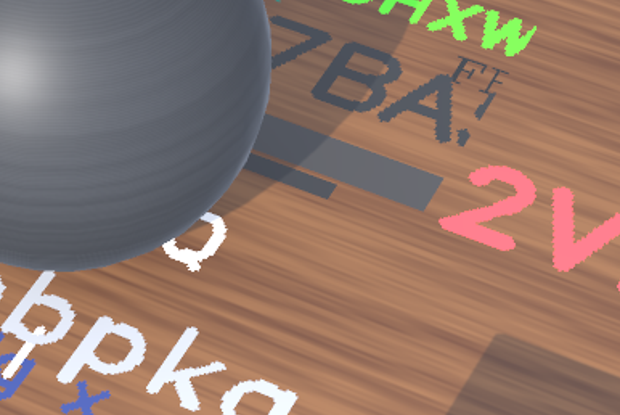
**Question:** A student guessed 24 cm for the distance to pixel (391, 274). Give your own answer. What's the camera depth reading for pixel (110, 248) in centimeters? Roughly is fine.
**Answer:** 28 cm

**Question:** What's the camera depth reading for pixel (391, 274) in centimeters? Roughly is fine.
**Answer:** 30 cm

